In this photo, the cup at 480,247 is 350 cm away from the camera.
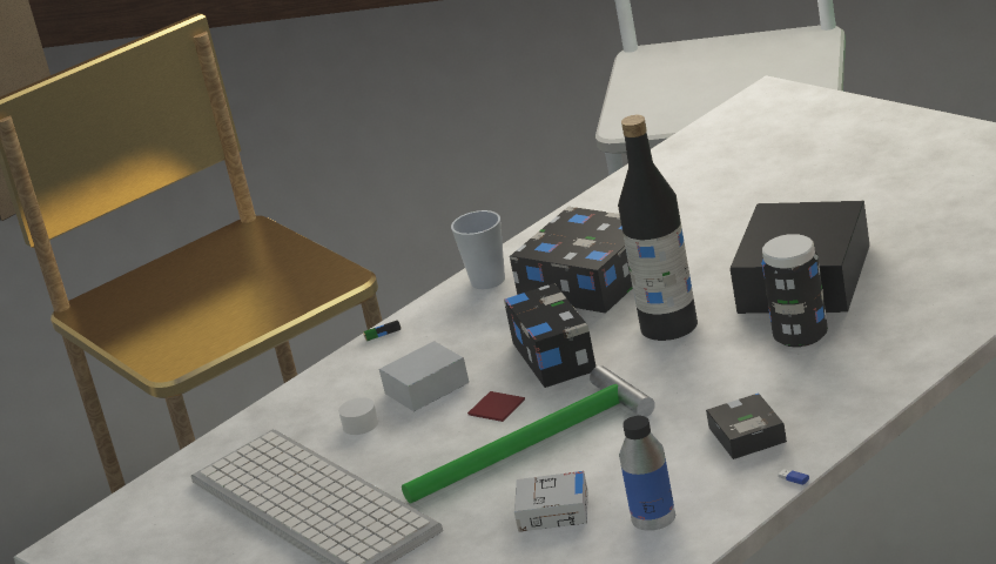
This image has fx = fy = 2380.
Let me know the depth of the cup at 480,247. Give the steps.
Depth = 350.0 cm (as stated)
No estimate is needed, so the answer is 350.0 cm.
